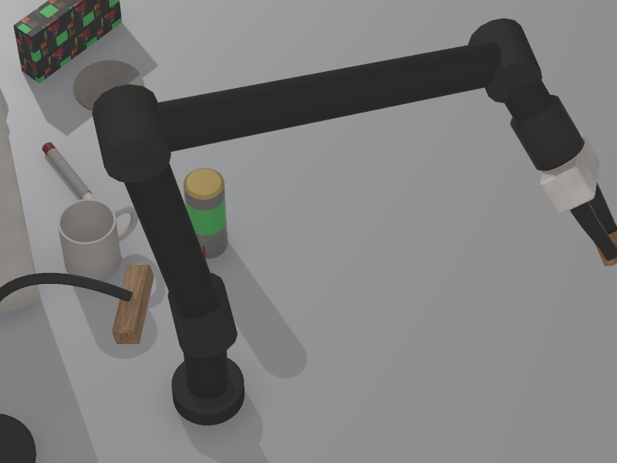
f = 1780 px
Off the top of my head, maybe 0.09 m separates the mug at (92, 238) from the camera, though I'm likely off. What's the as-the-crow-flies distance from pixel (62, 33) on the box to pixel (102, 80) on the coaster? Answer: Approx. 0.09 m.
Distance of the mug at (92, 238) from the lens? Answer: Approx. 2.41 m.
